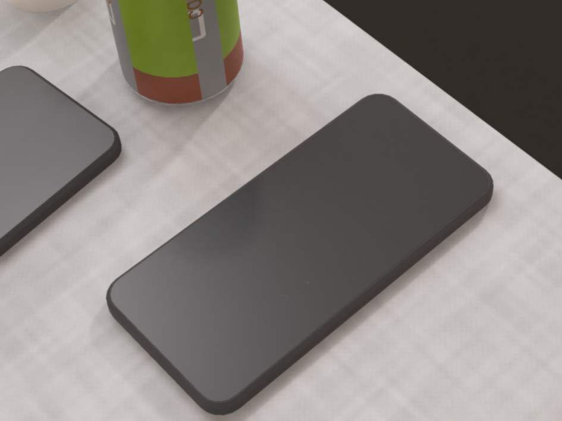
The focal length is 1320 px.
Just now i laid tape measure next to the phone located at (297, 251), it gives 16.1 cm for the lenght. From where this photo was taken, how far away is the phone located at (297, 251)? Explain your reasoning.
Real size ≈ 16.1 cm (given)
Edges: (156, 361), (436, 131)
Size in the image = √((436 − 156)² + (361 − 131)²) = 362 px
Depth = focal length × real size ÷ size in the image = 1320 × 16.1 ÷ 362 = 58.7 cm
